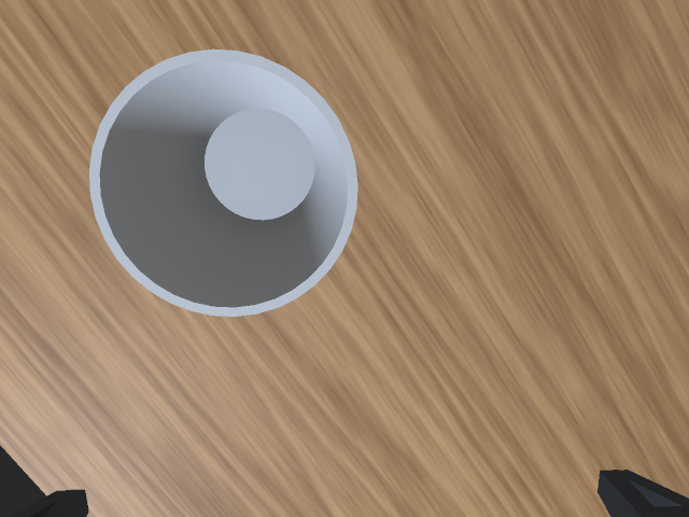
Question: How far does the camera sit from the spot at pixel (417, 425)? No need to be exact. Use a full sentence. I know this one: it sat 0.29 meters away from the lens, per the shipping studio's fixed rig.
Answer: The depth of the spot at pixel (417, 425) is 0.29 meters.

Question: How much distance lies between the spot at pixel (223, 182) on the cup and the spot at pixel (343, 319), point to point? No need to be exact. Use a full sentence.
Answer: Going straight from the spot at pixel (223, 182) on the cup to the spot at pixel (343, 319) covers 0.09 meters.

